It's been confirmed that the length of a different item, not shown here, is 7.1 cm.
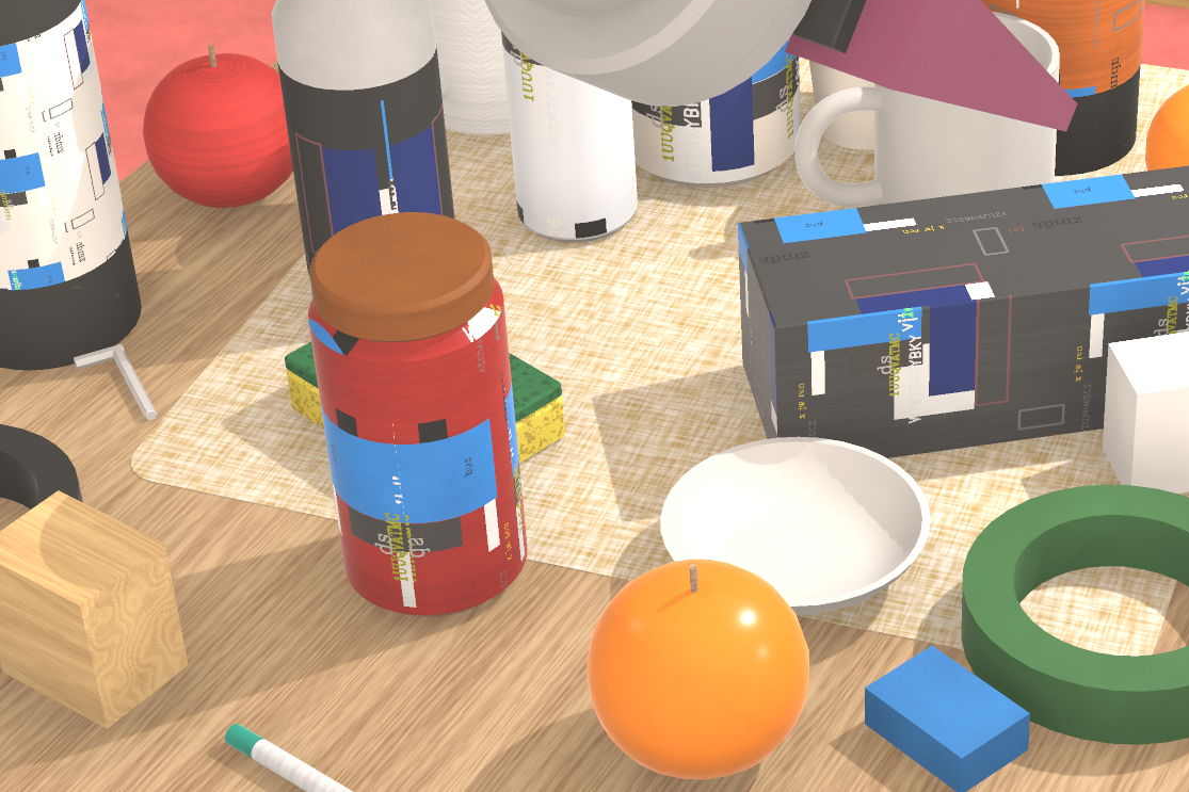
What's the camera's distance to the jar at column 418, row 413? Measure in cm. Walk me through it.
Actual span ≈ 14.6 cm
Opposite edges: (392, 213), (449, 614)
Span in the image = √((449 - 392)² + (614 - 213)²) = 405 px
Focal length ≈ 2730 px
Distance = focal length × actual span / span in the image = 2730 × 14.6 / 405 = 98.4 cm
